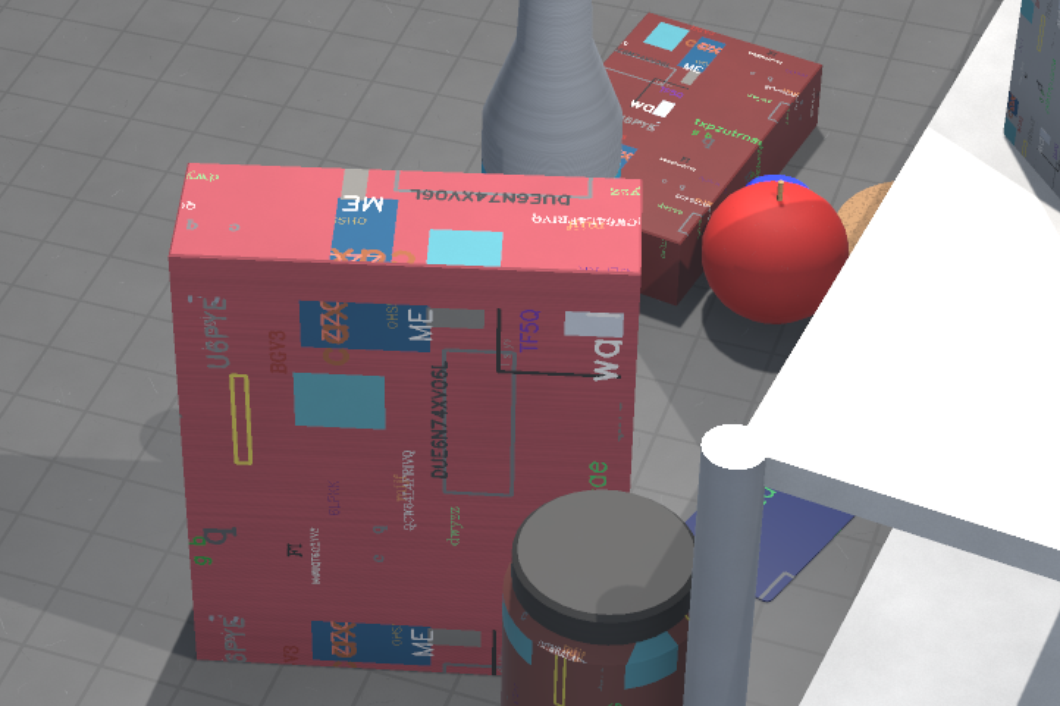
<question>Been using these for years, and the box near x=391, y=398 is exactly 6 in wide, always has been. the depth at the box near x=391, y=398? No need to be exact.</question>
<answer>40 in from the camera.</answer>
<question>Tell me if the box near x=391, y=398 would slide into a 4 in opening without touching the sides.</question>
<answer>No</answer>
